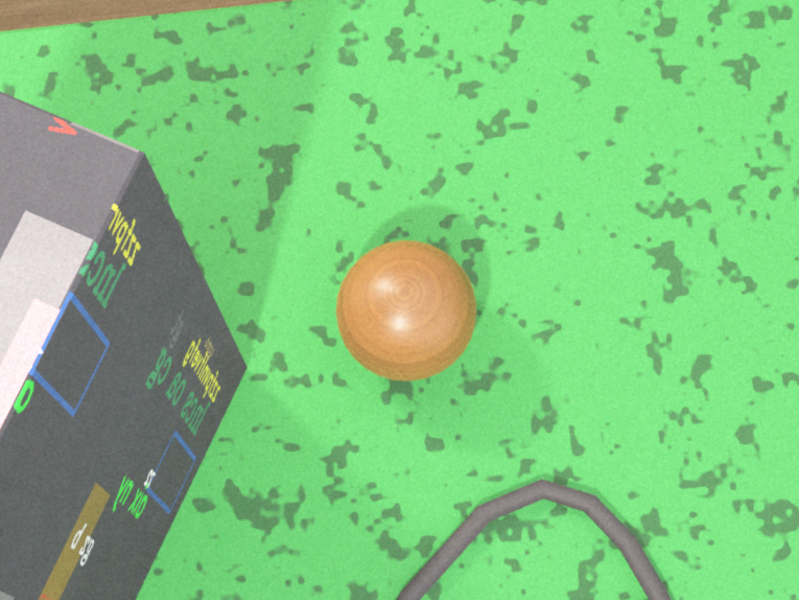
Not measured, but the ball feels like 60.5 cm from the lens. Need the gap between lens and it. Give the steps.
Real size ≈ 4.1 cm
Opposite edges: (336, 310), (475, 310)
Size in pixels = 475 - 336 = 139 px
Focal length ≈ 1840 px
Distance from the camera = focal length · real size / size in pixels = 1840 · 4.1 / 139 = 54.3 cm
